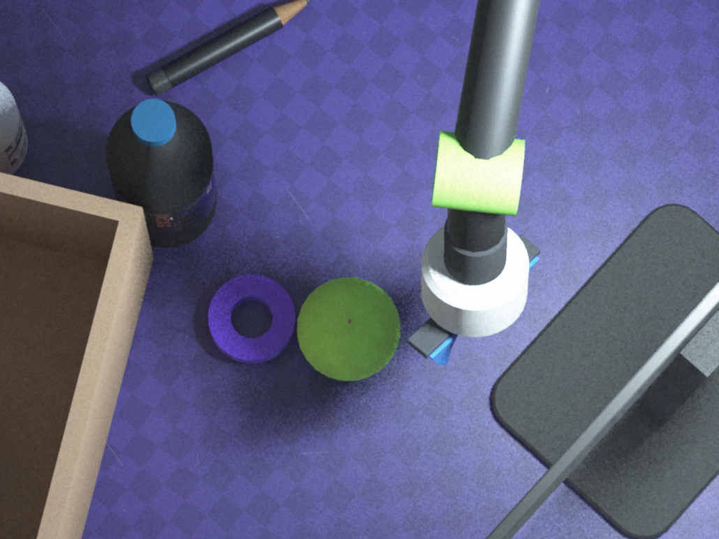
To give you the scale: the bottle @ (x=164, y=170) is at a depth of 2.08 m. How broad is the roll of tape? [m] About 0.05 m
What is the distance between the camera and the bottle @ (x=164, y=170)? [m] 2.08 m
